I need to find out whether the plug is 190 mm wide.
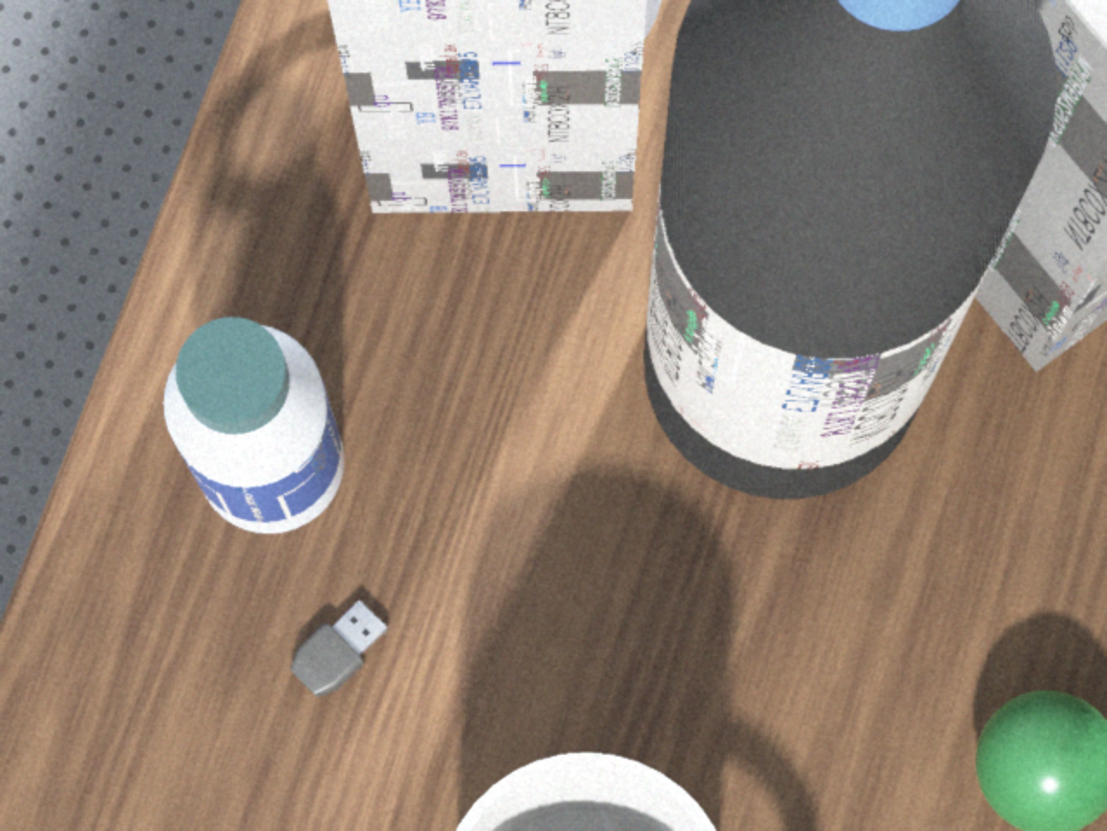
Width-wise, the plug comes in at 17 mm.
